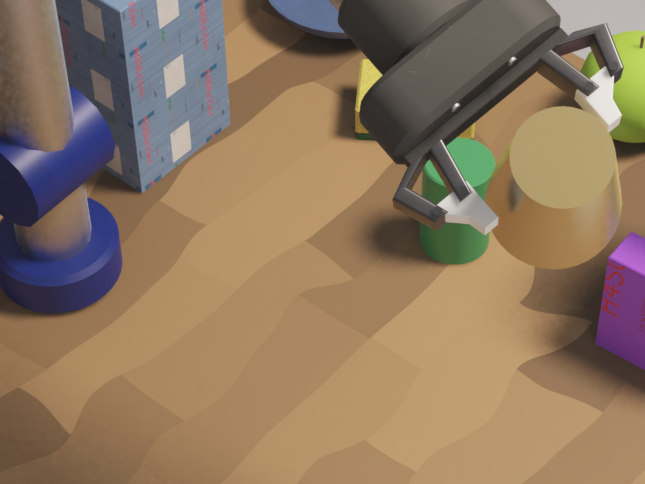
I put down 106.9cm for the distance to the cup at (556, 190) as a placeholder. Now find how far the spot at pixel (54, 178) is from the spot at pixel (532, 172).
about 41.7cm

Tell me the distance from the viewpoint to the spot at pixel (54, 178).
about 114.3cm

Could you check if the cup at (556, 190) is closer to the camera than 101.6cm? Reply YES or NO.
YES

